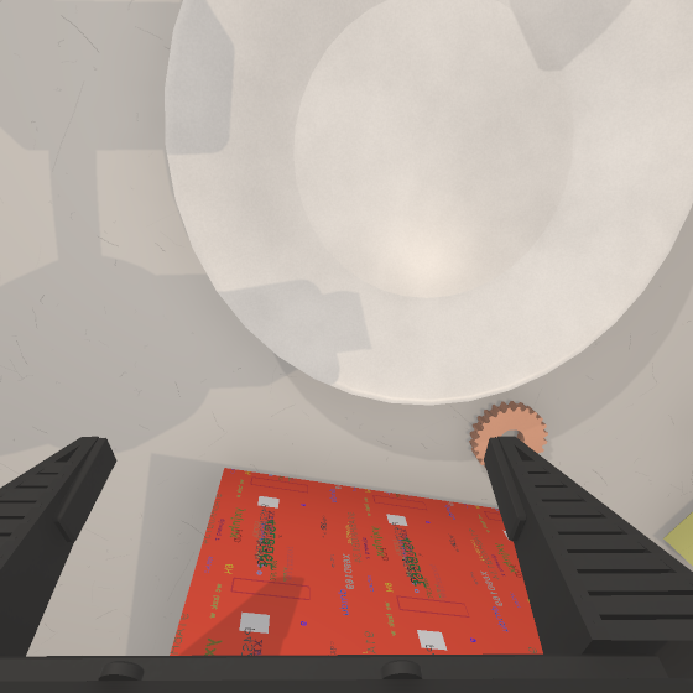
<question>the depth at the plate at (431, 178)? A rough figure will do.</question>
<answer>approx. 7 inches</answer>
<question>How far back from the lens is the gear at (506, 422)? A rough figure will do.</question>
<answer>approx. 8 inches</answer>
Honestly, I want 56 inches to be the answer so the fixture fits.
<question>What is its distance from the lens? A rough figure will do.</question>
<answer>approx. 8 inches</answer>
